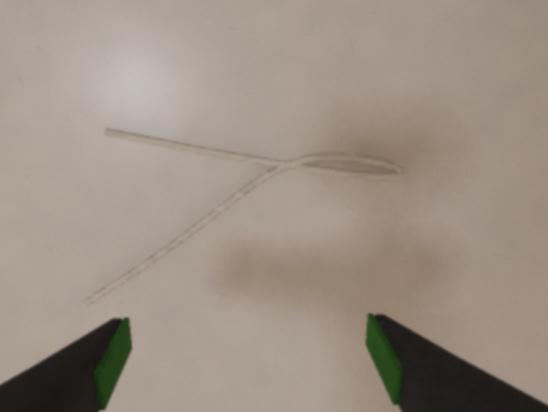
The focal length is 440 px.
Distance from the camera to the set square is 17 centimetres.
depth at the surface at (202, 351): 41.3 centimetres.
